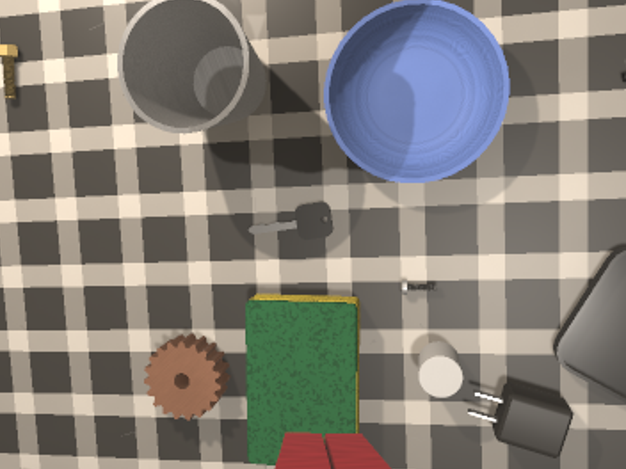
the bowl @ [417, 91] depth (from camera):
43 cm
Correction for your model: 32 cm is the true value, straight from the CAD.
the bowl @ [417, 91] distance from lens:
32 cm
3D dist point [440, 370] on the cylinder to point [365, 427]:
6 cm
